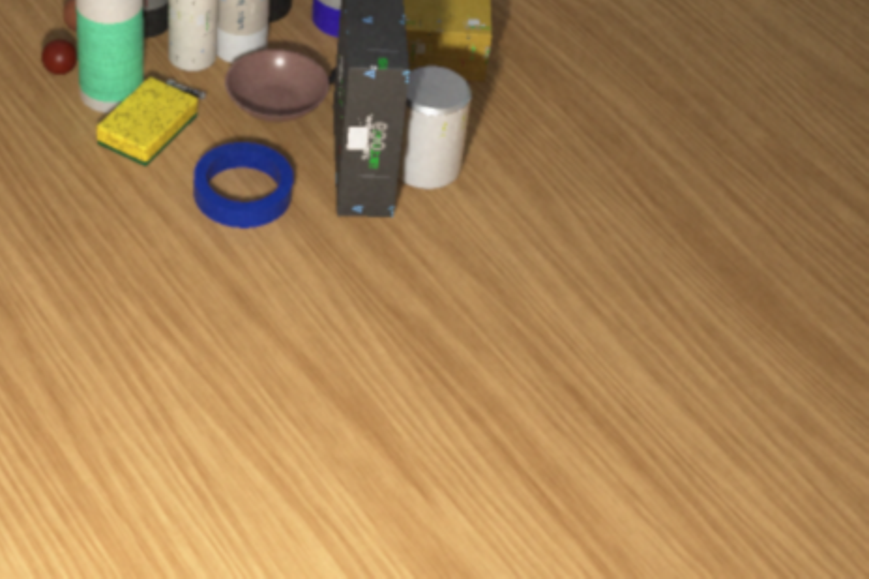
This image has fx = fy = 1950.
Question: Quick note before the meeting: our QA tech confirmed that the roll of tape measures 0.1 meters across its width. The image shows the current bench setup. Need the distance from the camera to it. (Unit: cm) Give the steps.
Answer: Physical size ≈ 10.0 cm (from the question)
Edges: (193, 185), (291, 185)
Size in the image = 291 - 193 = 98 px
Depth = focal length * physical size / size in the image = 1950 * 10.0 / 98 = 199.0 cm
